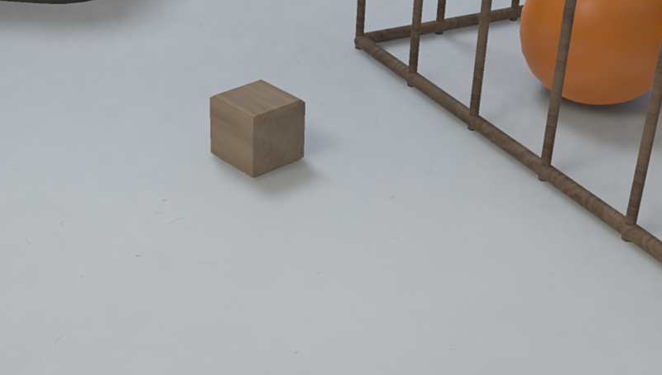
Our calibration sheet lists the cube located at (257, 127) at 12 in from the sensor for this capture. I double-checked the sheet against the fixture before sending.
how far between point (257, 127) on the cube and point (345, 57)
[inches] 3.7 in.
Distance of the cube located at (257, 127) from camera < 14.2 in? Yes.
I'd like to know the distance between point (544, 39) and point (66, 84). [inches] 6.2 in.
